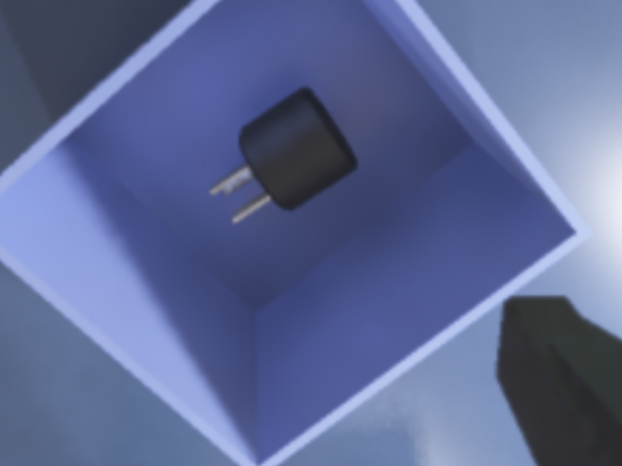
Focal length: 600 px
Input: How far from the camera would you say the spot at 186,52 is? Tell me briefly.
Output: I'd estimate 202 millimeters.
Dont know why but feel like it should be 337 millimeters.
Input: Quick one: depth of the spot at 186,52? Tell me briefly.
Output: Close to 202 millimeters.
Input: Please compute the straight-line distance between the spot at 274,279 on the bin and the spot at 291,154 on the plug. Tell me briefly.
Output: Roughly 75 millimeters in a straight line.
